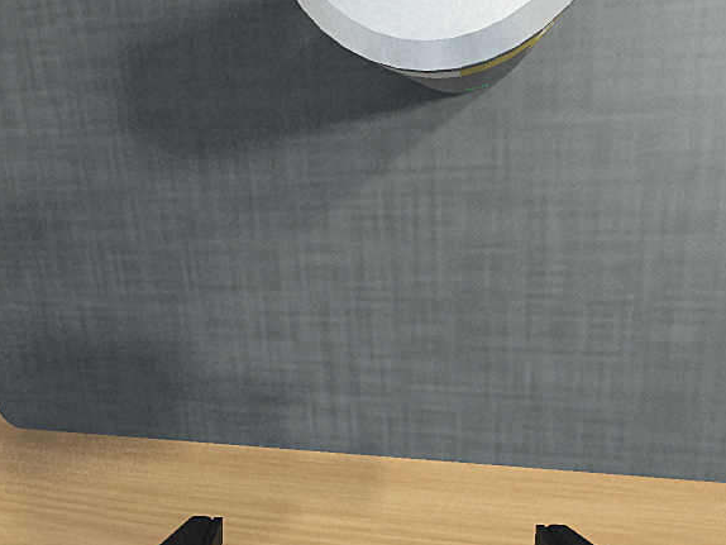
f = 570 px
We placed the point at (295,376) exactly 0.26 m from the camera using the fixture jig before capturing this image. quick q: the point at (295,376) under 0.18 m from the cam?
no
